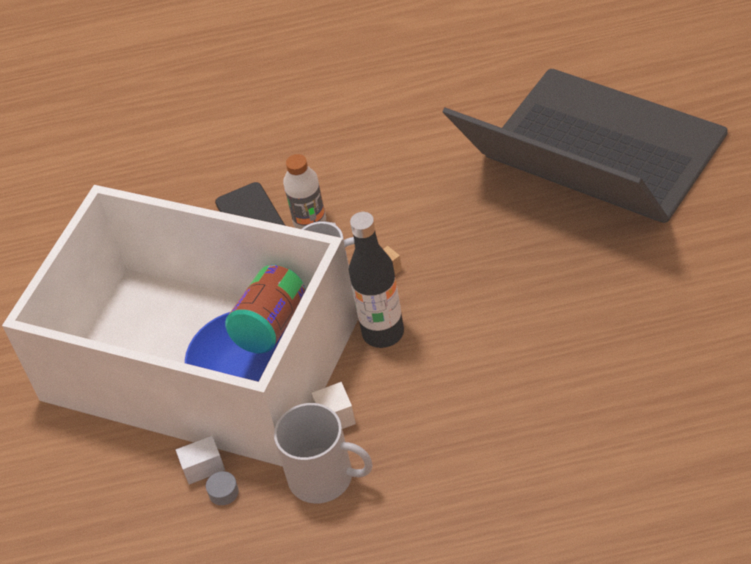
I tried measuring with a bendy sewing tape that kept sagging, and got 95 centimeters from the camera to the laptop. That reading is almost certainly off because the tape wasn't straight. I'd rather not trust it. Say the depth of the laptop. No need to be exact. 231 centimeters
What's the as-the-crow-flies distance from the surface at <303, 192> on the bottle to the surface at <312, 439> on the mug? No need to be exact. 39 centimeters
